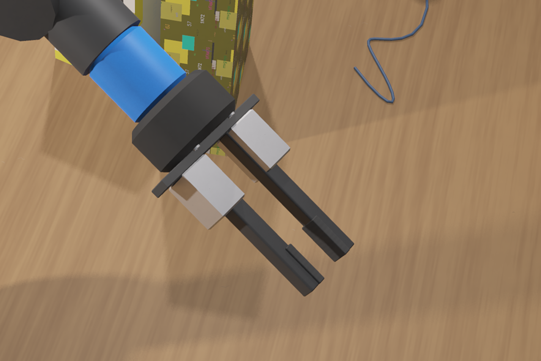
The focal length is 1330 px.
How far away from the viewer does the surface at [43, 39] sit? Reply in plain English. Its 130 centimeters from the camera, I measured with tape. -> The range from the camera to the surface at [43, 39] is 130 centimeters.
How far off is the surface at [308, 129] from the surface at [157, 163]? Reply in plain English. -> The distance from the surface at [157, 163] to the surface at [308, 129] is 50.1 centimeters.
